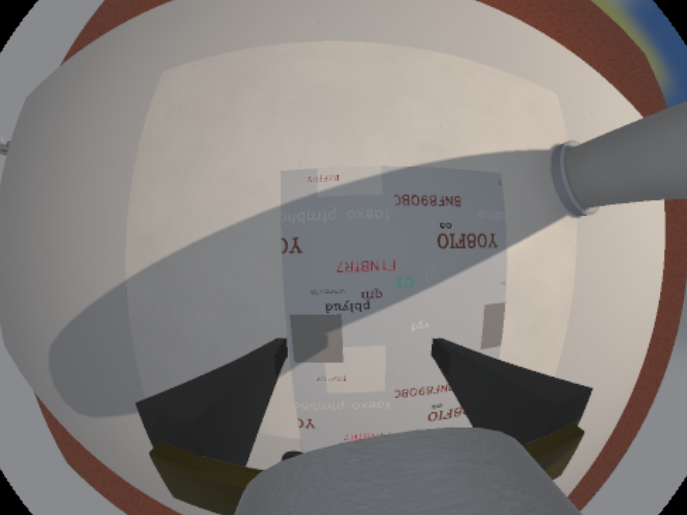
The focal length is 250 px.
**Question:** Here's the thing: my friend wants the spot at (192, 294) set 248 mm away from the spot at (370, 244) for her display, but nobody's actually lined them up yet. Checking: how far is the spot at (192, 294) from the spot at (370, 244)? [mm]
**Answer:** 177 millimeters

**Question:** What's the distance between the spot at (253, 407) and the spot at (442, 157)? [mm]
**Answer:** 230 millimeters

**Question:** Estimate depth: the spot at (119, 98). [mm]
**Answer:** 211 millimeters

